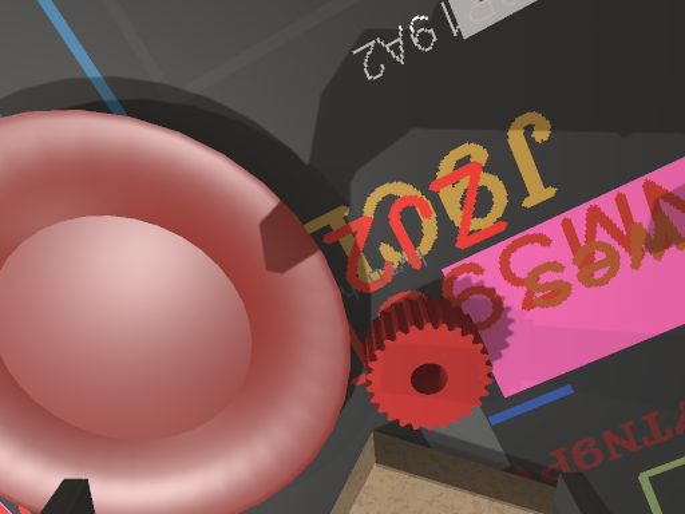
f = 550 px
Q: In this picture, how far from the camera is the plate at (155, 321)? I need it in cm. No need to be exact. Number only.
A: 21
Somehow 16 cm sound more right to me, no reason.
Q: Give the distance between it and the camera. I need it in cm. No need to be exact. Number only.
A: 21
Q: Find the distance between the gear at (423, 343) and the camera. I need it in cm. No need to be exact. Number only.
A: 19
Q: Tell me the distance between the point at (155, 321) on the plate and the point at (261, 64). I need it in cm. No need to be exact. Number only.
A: 10
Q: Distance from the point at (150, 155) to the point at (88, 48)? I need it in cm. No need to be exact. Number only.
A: 4
